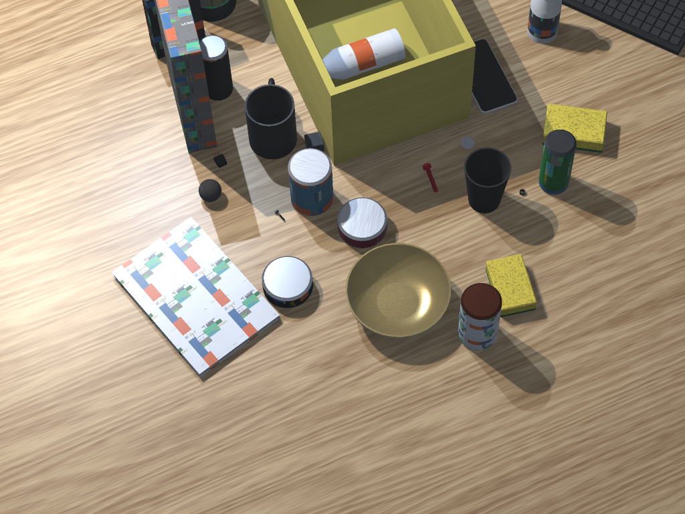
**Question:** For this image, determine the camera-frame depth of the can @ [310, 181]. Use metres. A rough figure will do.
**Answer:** 2.8

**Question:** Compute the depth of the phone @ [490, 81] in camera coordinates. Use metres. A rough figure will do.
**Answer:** 3

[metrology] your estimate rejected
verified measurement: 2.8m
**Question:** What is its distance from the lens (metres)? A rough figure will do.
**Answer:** 2.8

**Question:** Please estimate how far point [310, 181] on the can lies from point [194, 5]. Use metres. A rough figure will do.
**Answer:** 0.4

